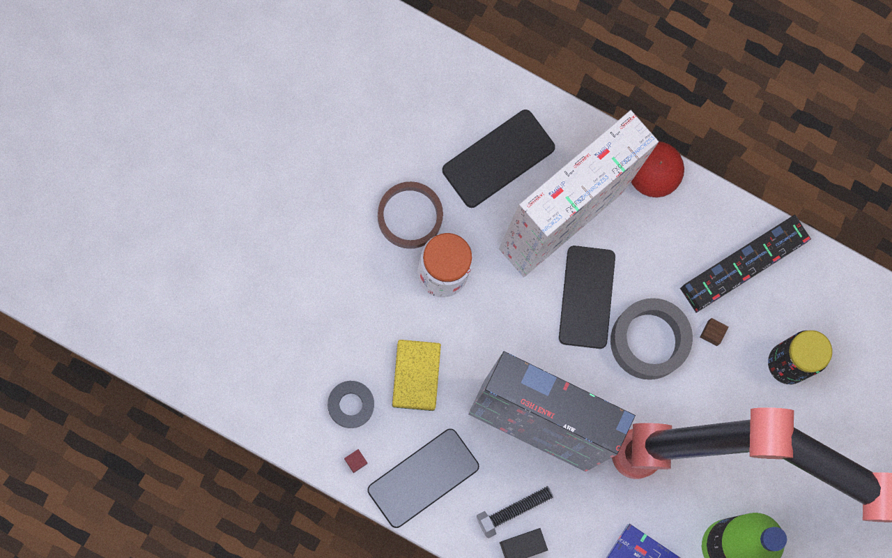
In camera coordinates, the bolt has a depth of 2.77 m.
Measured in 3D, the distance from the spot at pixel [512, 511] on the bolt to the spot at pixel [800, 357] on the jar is 0.45 m.
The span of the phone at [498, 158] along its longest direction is 0.16 m.
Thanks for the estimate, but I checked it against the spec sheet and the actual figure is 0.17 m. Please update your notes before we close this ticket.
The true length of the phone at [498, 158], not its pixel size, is 0.17 m.
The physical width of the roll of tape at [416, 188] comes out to 0.1 m.
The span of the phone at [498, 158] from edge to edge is 0.08 m.
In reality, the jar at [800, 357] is 0.06 m wide.
